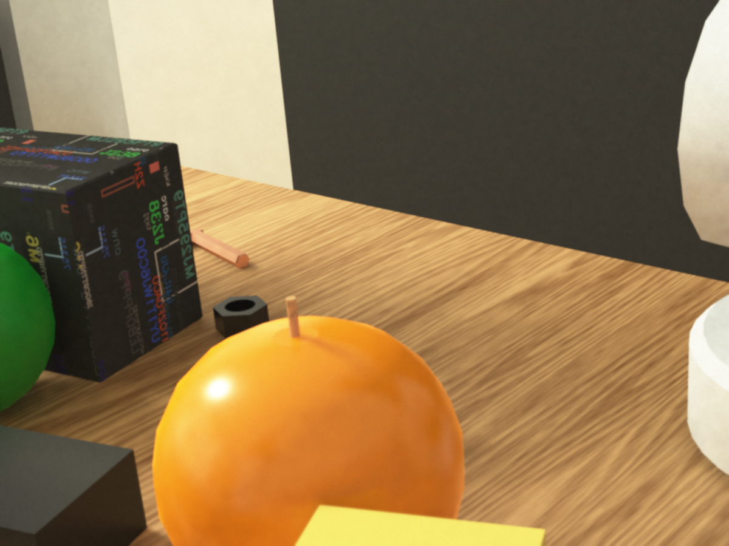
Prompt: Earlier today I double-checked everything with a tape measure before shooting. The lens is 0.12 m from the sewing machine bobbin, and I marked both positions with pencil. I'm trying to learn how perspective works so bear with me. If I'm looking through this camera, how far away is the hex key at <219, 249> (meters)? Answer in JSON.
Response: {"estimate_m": 0.555}

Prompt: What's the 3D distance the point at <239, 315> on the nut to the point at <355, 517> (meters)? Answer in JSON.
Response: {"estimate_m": 0.218}

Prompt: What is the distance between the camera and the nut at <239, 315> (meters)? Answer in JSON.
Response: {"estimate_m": 0.469}

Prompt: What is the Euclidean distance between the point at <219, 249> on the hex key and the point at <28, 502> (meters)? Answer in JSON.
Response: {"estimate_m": 0.246}

